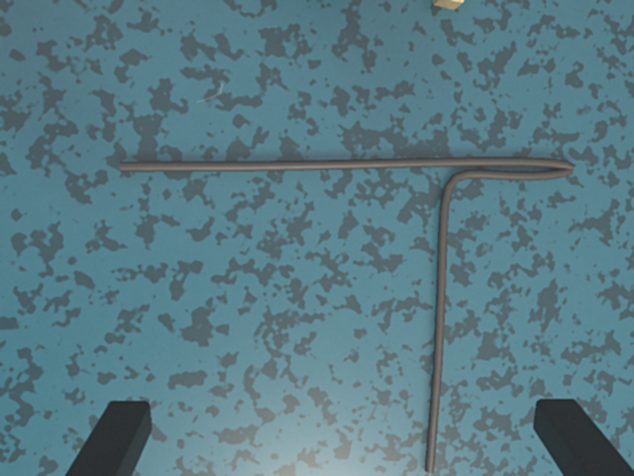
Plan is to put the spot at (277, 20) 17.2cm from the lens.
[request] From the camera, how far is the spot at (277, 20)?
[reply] The spot at (277, 20) sits 23.5cm from the camera.
